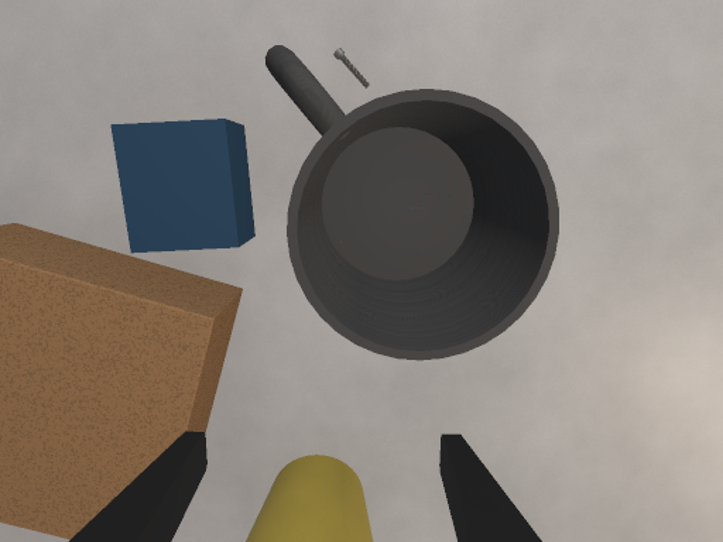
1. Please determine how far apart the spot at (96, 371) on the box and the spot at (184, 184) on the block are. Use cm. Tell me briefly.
I'd say 8.6 centimetres.
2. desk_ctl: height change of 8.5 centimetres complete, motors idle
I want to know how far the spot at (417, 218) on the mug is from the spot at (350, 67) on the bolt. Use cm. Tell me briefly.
Roughly 7.6 centimetres.
